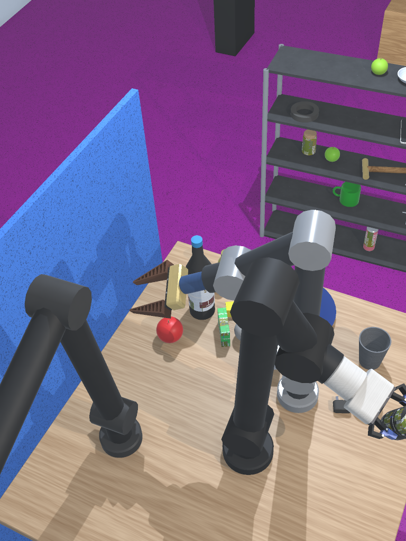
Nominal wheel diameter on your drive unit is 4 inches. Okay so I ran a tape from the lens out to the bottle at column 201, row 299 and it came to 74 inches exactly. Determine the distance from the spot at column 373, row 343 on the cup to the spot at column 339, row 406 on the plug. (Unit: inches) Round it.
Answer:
8 inches
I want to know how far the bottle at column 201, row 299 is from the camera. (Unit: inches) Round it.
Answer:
74 inches
